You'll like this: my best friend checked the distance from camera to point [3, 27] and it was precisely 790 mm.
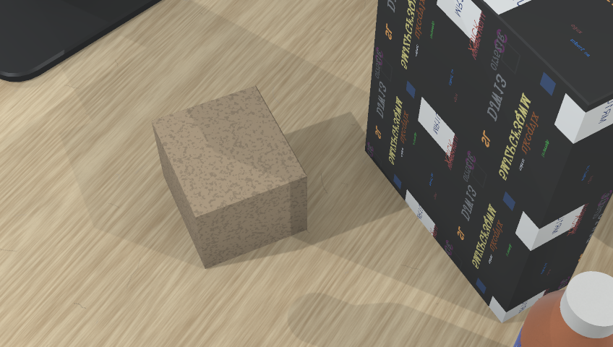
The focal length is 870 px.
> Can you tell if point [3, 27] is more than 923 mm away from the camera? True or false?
false
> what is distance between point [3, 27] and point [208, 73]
~195 mm
